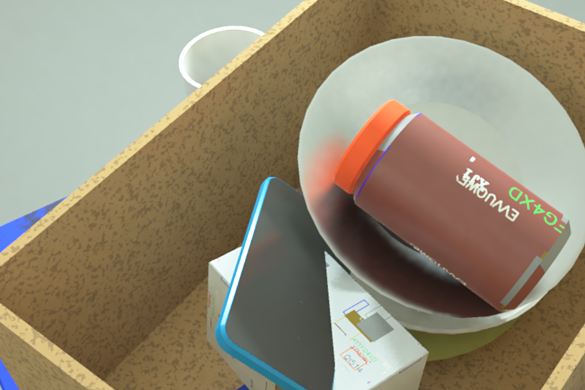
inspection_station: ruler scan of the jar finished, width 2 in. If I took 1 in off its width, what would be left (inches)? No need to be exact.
1 in
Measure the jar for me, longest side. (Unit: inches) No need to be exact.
about 4 in
